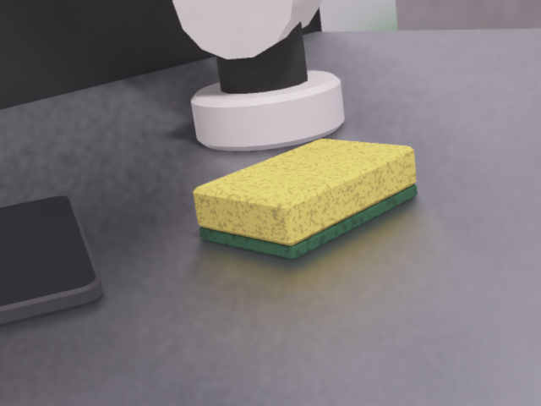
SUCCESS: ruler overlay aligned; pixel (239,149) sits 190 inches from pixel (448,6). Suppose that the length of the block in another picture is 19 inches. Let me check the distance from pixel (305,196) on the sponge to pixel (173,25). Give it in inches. Going straight from pixel (305,196) on the sponge to pixel (173,25) covers 29.5 inches.
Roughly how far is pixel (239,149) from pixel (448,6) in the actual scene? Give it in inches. From pixel (239,149) to pixel (448,6) it is 190 inches.
